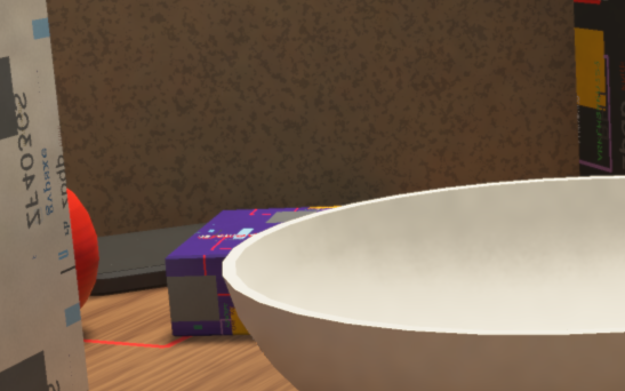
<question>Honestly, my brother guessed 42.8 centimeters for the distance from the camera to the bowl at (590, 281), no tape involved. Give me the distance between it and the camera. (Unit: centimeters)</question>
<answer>46.8 centimeters.</answer>
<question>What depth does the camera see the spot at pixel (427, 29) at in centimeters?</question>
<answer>69.2 centimeters.</answer>
